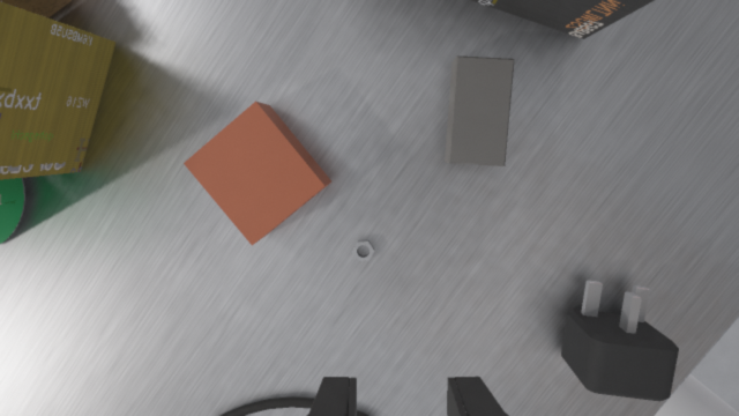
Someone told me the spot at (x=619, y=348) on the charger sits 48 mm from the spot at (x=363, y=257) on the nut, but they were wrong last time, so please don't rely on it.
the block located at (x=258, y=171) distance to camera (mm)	244
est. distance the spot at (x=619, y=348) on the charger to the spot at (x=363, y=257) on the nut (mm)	122
